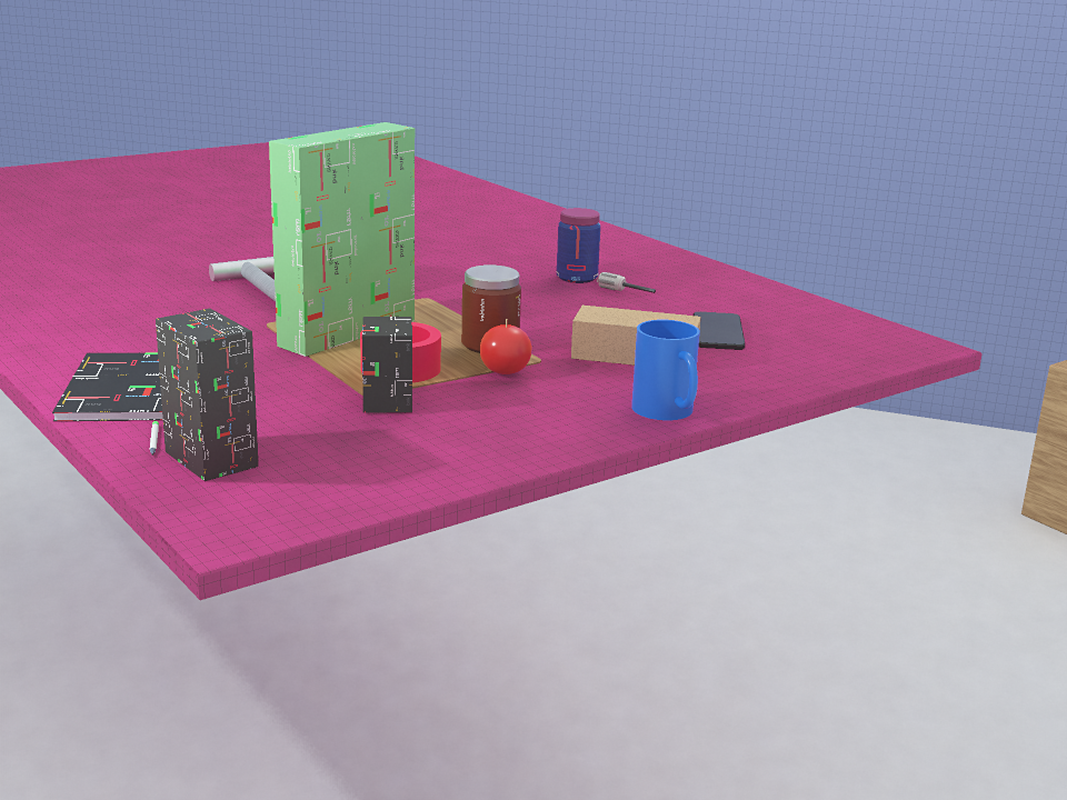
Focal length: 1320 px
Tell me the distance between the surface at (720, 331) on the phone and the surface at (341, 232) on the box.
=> approximately 0.56 meters
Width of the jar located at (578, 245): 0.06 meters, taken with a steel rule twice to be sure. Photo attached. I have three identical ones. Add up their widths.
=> 0.18 meters
